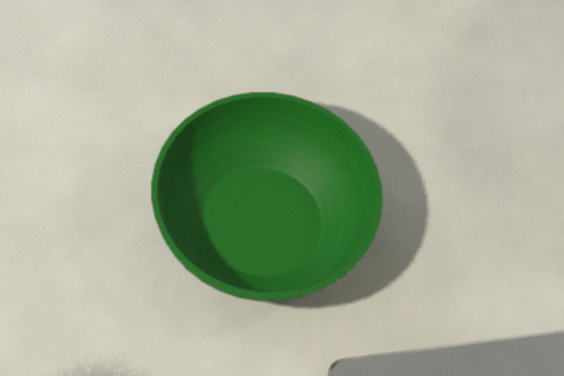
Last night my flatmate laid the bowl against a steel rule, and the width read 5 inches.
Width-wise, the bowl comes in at 5 inches.
